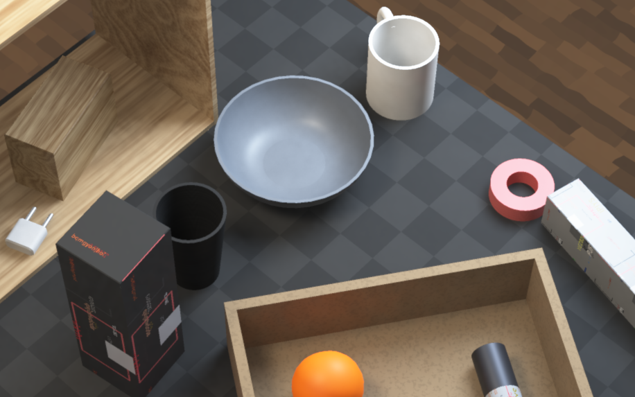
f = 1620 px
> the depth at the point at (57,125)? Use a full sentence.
The camera depth at the point at (57,125) is 1.57 meters.
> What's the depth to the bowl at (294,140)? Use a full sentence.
The distance from the camera to the bowl at (294,140) is 1.66 meters.
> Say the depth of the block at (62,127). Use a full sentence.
The depth of the block at (62,127) is 1.57 meters.
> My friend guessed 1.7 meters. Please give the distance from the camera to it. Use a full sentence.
The distance between the lens and the block at (62,127) is 1.57 meters.
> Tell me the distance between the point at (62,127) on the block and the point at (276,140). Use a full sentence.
From the point at (62,127) on the block to the point at (276,140) it is 0.23 meters.
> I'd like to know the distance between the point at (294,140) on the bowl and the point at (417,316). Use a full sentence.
The straight-line distance between the point at (294,140) on the bowl and the point at (417,316) is 0.24 meters.
